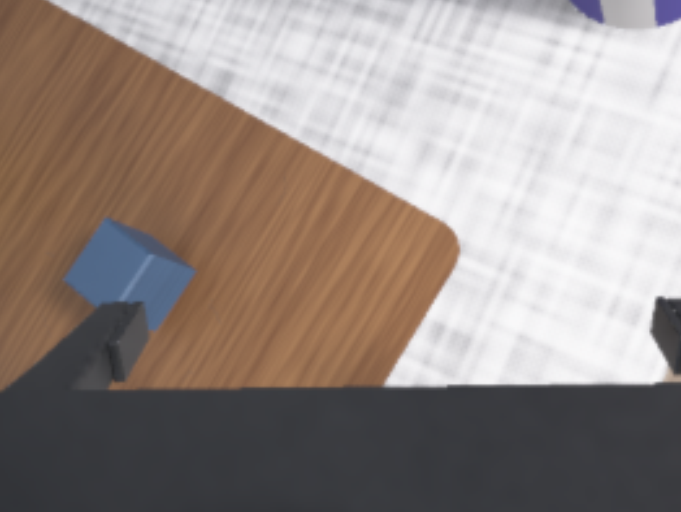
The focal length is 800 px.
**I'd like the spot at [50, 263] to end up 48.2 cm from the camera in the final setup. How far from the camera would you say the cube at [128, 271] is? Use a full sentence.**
The cube at [128, 271] has a depth from the camera of 31.7 cm.

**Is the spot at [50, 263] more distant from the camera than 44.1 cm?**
no

